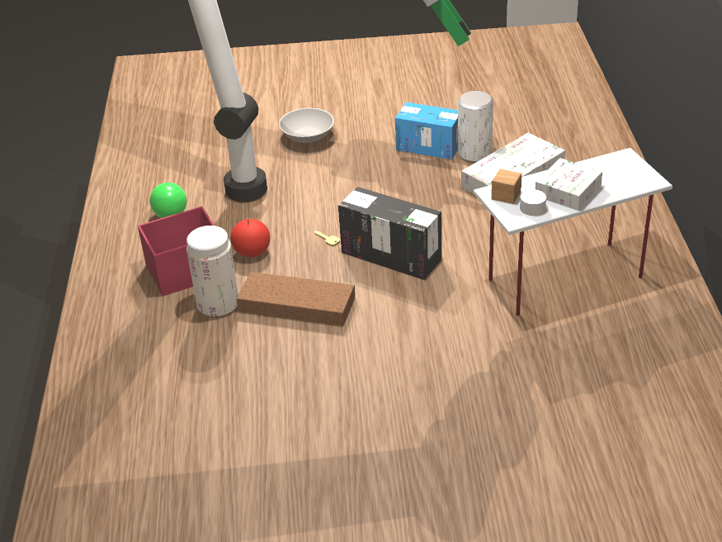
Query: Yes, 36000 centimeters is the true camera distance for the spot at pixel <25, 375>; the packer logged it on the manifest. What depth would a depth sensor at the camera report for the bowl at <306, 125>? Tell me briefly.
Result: Roughly 230 centimeters from the viewpoint.
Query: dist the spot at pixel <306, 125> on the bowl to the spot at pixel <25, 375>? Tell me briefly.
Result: Somewhere around 94 centimeters.
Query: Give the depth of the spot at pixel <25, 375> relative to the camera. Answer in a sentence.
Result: Roughly 266 centimeters. The 36000 centimeters figure must have the wrong number or unit.
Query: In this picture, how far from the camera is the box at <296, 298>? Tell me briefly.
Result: Looks like 183 centimeters.
